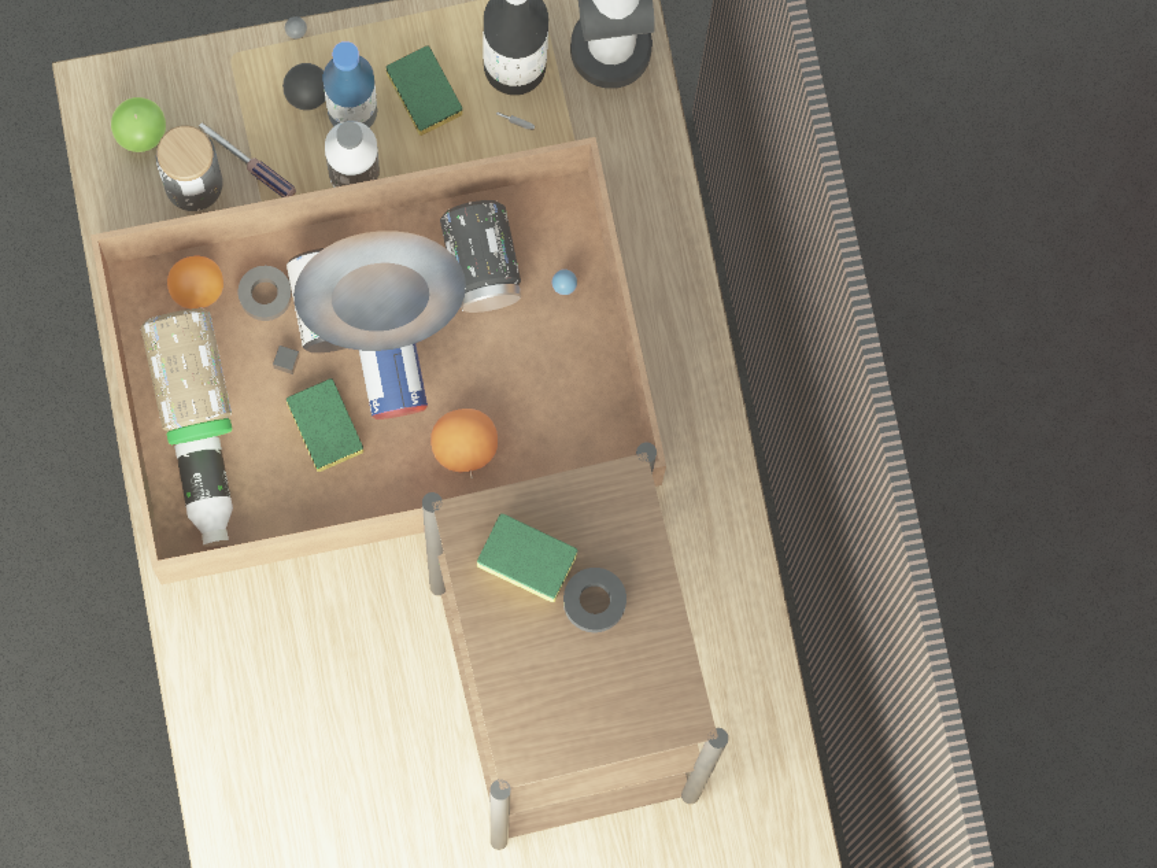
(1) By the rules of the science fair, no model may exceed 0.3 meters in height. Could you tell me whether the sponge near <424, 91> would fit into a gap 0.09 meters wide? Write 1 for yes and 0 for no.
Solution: 1
